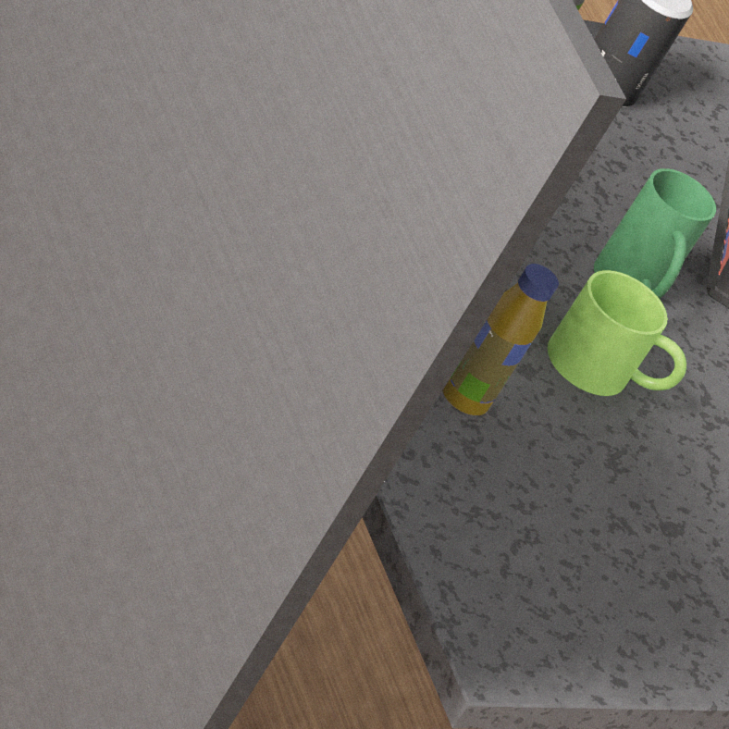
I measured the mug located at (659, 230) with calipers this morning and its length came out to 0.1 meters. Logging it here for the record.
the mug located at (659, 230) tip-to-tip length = 0.1 meters.
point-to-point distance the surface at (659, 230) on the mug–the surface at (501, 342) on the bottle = 0.27 meters.
